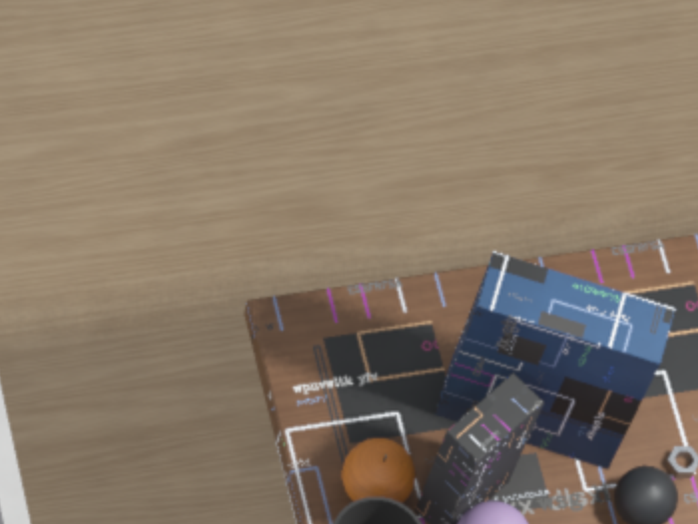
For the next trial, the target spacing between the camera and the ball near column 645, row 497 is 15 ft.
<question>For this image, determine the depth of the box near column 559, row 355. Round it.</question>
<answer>About 11 ft.</answer>
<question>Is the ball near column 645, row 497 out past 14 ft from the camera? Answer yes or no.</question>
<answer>no</answer>
